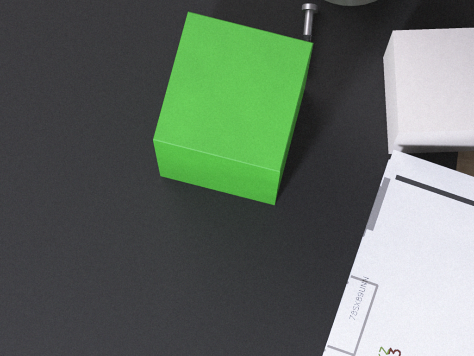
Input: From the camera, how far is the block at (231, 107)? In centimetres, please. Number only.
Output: 70.8
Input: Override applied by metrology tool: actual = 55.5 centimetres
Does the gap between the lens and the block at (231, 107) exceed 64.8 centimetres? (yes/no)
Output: no
